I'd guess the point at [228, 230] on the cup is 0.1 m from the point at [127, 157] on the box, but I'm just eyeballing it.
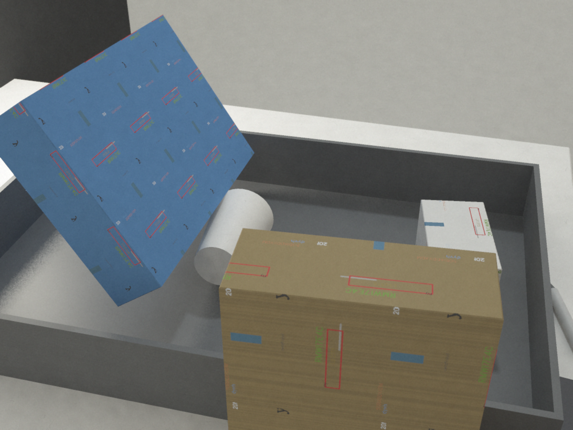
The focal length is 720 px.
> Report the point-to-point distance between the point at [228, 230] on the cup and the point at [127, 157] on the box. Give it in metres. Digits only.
0.138
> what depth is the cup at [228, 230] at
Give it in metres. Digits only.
0.758
